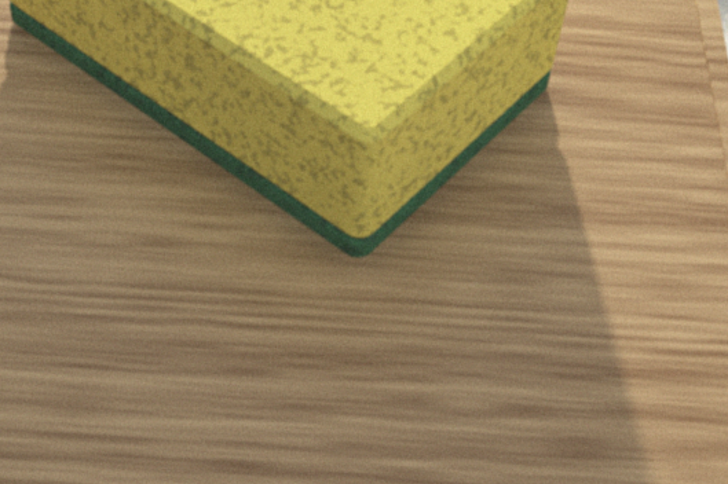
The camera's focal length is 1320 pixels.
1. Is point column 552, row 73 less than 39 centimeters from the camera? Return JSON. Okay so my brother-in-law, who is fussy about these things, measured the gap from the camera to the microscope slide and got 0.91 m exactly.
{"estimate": true}
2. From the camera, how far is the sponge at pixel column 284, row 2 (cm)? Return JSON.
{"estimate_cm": 27.1}
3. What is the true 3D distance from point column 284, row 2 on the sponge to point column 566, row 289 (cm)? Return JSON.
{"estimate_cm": 8.4}
